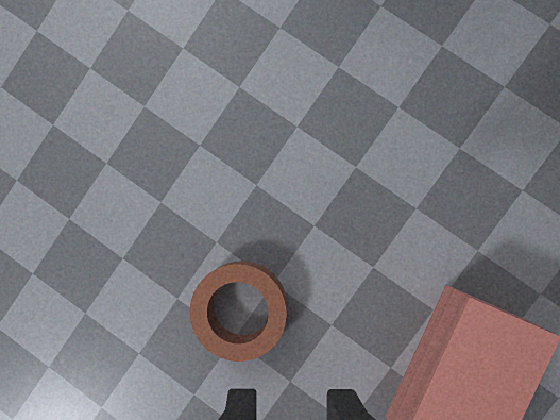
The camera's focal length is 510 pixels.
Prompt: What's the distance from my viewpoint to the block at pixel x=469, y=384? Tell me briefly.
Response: Close to 232 millimetres.

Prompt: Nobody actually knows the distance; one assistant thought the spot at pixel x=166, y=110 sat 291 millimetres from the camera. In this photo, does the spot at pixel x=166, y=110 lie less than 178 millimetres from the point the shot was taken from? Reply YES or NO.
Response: NO.

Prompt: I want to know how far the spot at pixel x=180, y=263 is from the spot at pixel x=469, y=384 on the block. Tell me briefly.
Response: It's about 157 millimetres.

